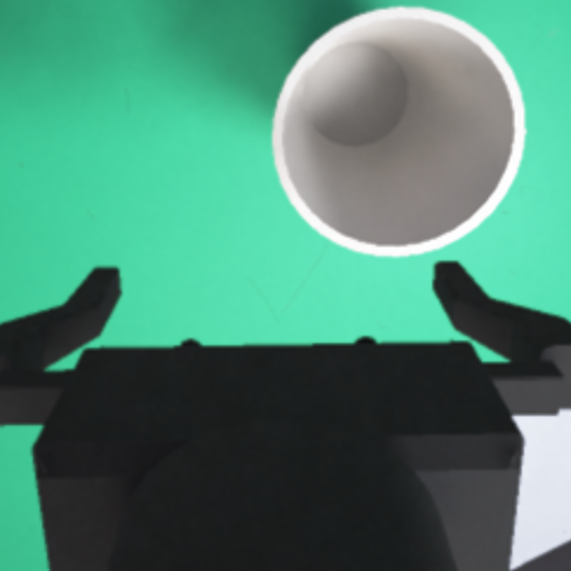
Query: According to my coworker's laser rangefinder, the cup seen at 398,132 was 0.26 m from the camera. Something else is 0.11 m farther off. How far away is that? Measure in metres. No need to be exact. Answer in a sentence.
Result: That would be 0.37 m.
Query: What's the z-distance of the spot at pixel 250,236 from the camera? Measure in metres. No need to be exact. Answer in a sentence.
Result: The spot at pixel 250,236 has a depth from the camera of 0.29 m.
